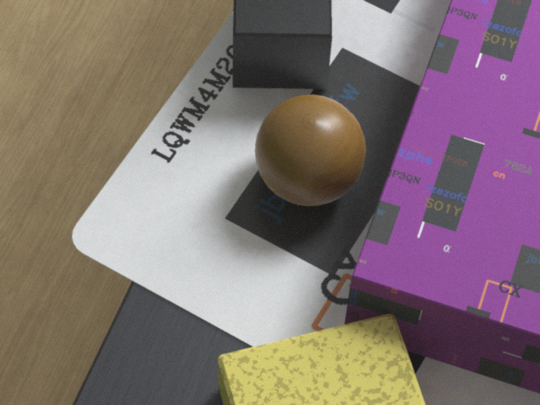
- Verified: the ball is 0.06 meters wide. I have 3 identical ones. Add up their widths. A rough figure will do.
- 0.18 meters
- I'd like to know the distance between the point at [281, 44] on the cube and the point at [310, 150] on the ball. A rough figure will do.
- 0.08 meters
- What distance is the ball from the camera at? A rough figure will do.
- 0.87 meters
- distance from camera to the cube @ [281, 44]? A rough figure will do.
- 0.92 meters
